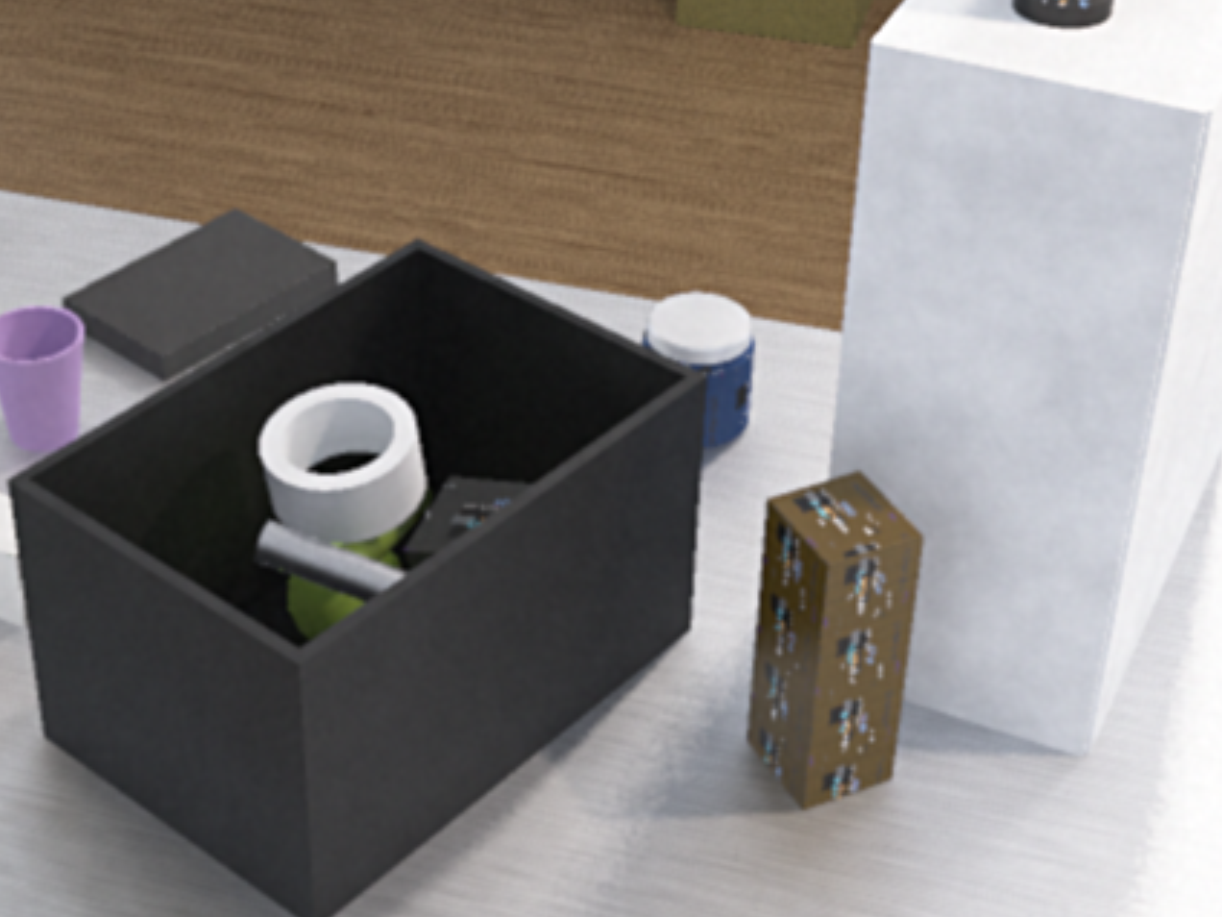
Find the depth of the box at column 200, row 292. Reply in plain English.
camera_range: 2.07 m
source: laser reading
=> The depth is 2.07 m.
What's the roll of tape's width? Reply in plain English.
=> 0.1 m
